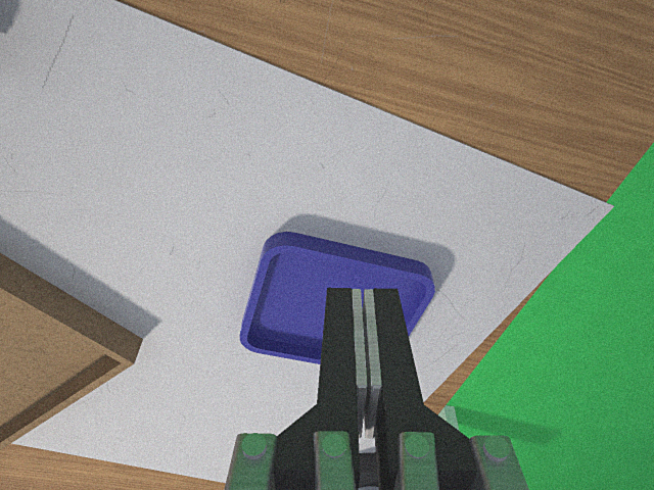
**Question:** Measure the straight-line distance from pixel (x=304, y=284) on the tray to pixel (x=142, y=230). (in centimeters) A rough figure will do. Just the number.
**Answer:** 10

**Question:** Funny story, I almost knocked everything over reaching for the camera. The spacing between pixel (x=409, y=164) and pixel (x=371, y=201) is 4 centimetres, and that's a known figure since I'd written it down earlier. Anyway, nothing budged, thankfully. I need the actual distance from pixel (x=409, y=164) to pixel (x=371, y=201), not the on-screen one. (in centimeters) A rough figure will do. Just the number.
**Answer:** 4

